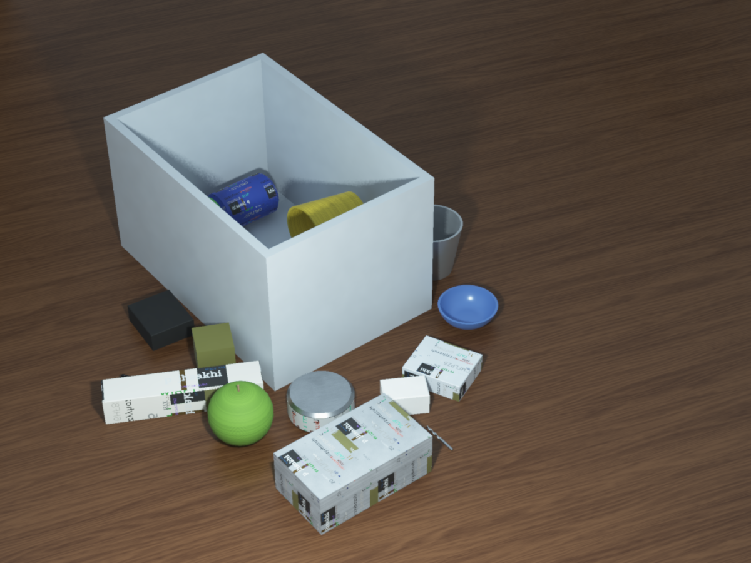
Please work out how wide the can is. 0.3 feet
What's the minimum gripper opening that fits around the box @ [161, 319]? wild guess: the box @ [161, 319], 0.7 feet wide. 0.2 feet
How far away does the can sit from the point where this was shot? 6.5 feet
